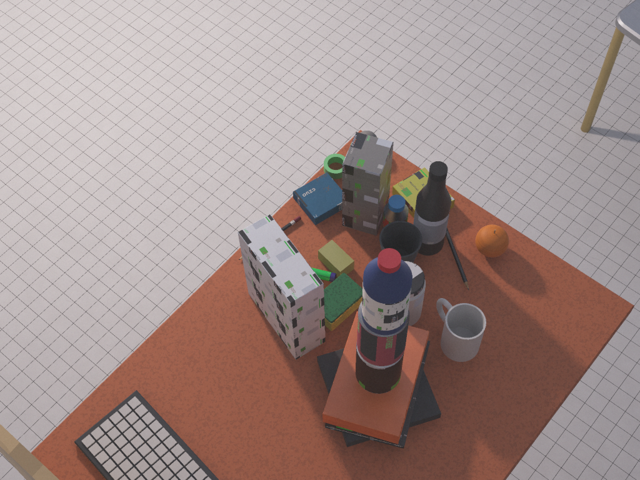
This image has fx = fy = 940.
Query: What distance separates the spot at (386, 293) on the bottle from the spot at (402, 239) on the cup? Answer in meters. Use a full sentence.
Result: The vector from the spot at (386, 293) on the bottle to the spot at (402, 239) on the cup has a length of 0.49m.
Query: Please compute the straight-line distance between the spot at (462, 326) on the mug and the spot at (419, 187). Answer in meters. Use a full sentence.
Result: The spot at (462, 326) on the mug and the spot at (419, 187) are 0.29m apart.
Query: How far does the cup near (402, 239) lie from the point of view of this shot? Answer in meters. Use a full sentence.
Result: The cup near (402, 239) sits 1.7m from the camera.
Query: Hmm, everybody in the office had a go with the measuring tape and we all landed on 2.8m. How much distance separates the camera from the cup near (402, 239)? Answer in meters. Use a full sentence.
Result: The z-distance from the camera to the cup near (402, 239) is 2.8m.
